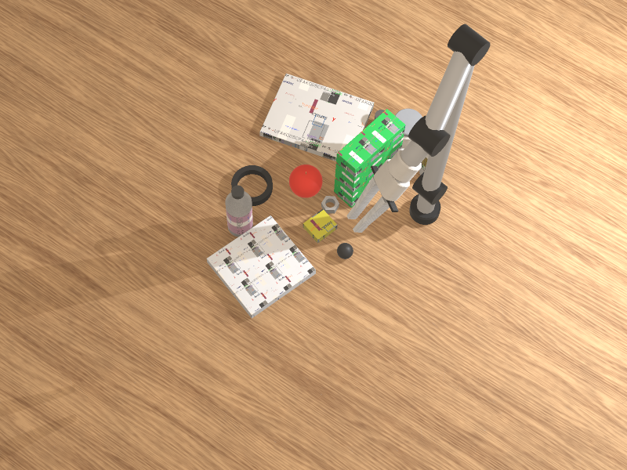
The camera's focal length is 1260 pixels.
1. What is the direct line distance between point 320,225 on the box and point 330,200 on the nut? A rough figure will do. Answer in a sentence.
That's roughly 8cm.
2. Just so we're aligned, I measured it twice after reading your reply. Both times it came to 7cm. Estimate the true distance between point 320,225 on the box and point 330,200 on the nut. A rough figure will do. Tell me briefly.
Straight line: 7cm.
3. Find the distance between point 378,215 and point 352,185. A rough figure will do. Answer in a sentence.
It comes to 32cm.
